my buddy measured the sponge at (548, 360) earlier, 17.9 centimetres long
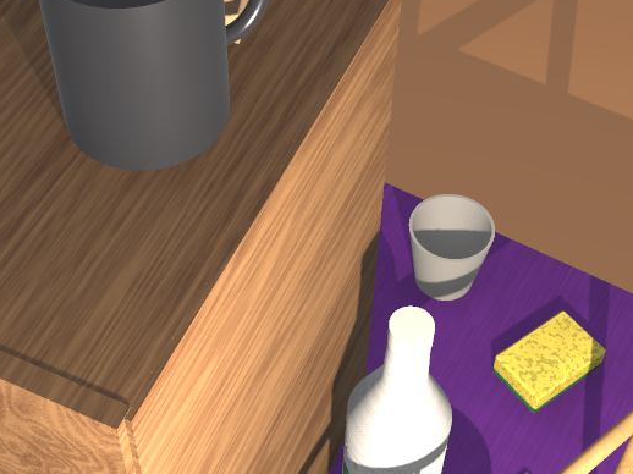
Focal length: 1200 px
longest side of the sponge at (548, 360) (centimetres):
17.9
